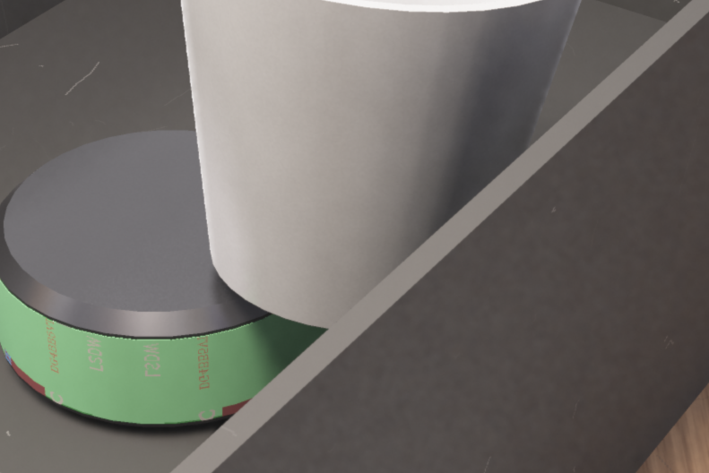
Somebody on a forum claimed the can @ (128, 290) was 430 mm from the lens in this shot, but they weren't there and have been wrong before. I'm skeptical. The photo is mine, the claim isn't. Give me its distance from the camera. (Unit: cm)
44.2

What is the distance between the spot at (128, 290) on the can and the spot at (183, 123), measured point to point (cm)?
13.3

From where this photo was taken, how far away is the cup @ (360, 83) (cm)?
38.1

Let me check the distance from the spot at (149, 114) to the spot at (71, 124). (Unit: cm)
2.3

